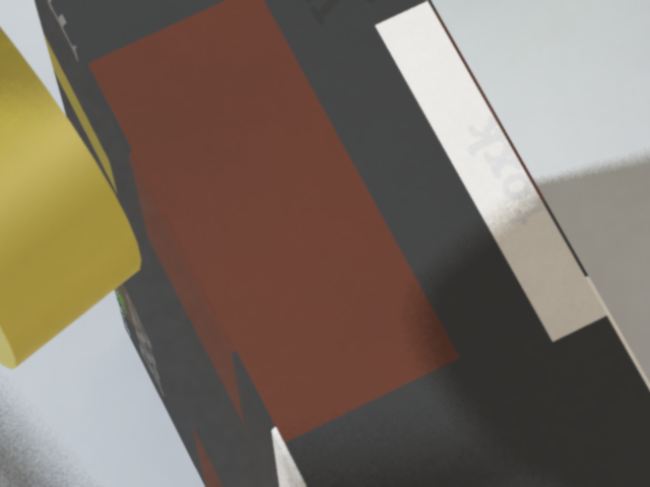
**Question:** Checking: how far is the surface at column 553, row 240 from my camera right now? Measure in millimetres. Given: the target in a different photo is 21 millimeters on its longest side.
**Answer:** 470 millimeters

